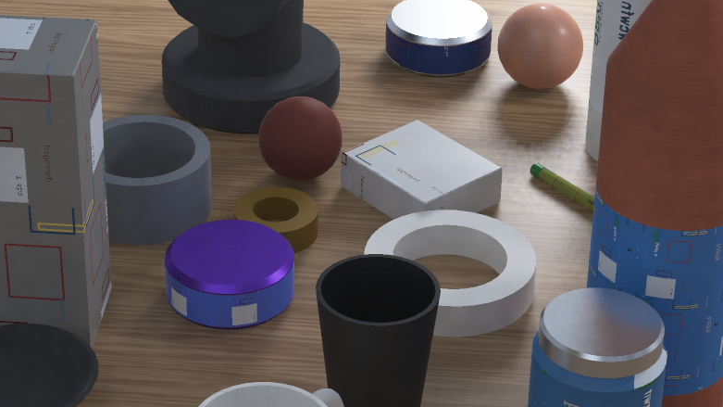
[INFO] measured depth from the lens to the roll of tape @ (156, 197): 1358 millimeters
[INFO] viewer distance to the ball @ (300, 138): 1411 millimeters
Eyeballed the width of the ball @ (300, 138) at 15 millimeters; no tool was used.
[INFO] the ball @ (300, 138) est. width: 60 millimeters
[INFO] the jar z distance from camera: 1071 millimeters
